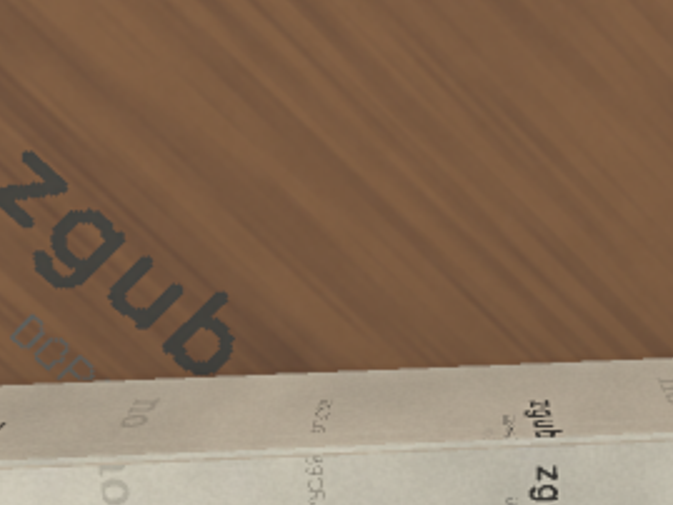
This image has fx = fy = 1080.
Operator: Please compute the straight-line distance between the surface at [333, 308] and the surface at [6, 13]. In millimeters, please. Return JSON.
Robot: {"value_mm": 71}
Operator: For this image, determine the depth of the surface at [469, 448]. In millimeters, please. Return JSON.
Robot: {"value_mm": 161}
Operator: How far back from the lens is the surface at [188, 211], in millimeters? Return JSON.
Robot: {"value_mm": 184}
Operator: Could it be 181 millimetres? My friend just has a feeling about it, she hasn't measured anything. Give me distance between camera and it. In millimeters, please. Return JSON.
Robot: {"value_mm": 184}
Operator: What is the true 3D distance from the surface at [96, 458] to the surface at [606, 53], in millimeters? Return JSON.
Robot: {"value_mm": 100}
